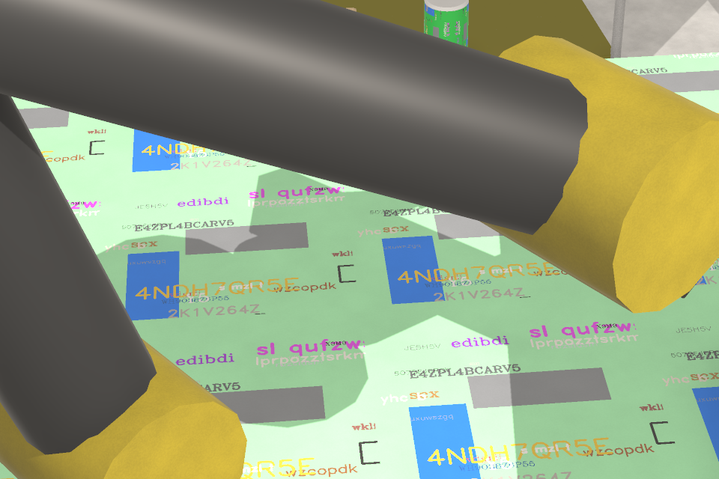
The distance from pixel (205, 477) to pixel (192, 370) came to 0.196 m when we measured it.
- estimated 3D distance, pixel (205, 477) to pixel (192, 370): 0.196 m
